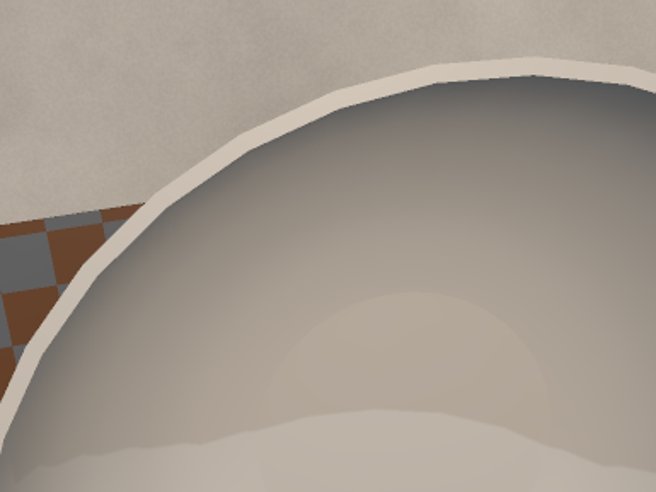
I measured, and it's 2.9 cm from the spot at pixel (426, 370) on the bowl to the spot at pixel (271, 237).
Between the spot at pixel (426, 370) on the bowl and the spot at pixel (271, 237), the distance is 2.9 cm.
